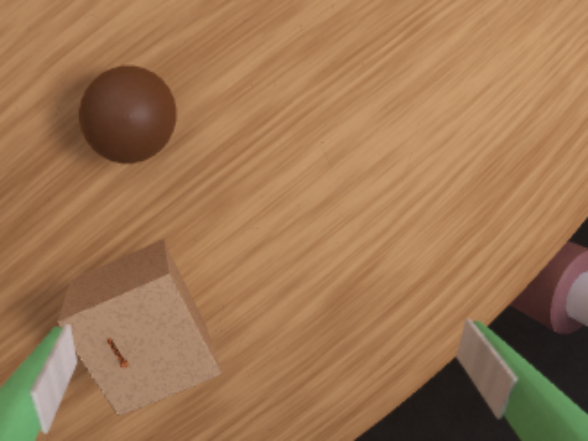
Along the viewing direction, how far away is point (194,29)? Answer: The camera is 274 mm from point (194,29).
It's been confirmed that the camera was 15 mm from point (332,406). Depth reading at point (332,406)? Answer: About 381 mm, going by the photo. Is 15 mm a typo?
